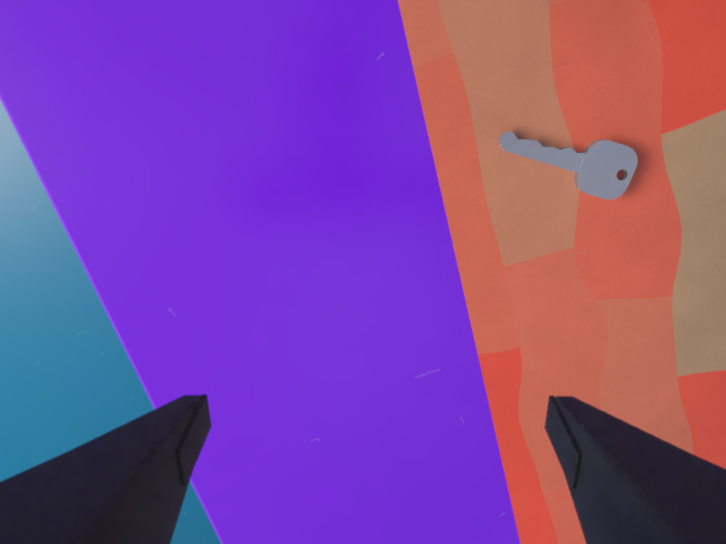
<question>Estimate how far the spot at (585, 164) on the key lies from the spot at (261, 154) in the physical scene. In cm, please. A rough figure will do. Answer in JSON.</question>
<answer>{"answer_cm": 12}</answer>
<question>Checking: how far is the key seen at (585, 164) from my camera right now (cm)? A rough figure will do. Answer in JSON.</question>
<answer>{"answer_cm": 20}</answer>
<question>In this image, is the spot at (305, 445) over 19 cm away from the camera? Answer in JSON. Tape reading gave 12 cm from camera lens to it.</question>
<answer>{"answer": false}</answer>
